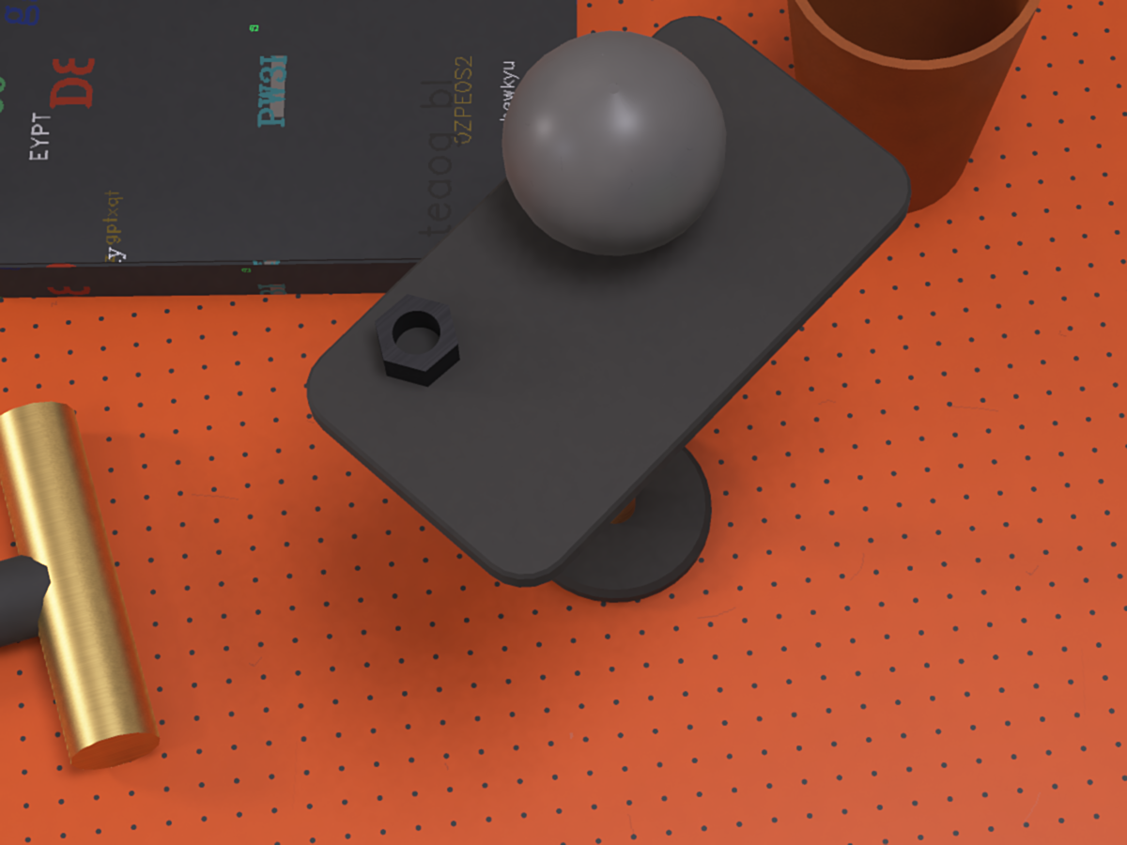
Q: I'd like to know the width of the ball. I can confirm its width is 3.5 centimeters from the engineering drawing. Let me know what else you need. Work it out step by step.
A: True size = 3.5 cm (your figure)
No estimate is needed, so the answer is 3.5 cm.
